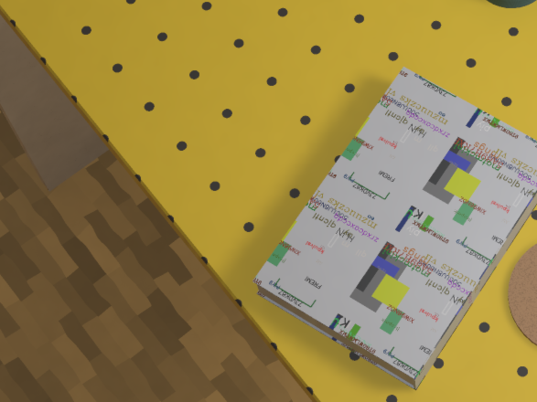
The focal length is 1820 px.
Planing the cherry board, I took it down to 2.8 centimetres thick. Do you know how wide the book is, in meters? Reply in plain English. 0.16 metres or so.
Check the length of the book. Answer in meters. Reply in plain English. About 0.22 metres.
